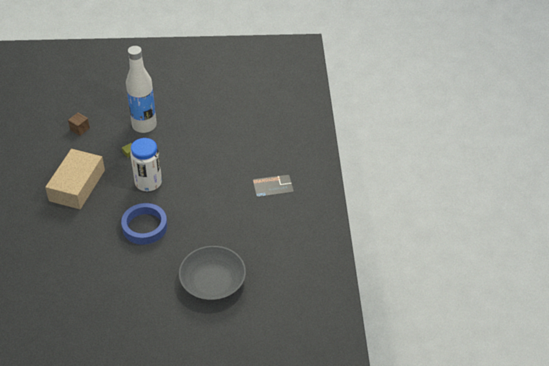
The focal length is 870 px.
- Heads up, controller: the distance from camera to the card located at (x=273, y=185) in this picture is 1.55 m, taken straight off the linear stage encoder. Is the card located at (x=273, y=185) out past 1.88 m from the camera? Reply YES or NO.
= NO
